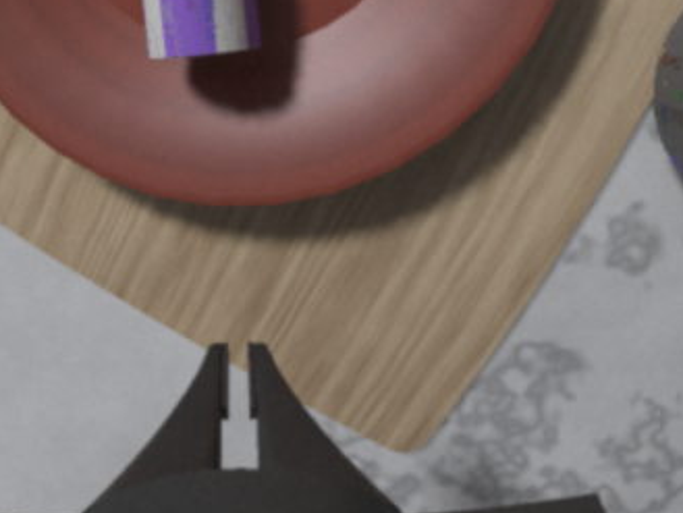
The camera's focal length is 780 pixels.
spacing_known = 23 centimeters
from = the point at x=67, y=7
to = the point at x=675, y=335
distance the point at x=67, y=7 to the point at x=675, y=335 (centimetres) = 23
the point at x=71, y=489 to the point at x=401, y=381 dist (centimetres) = 15
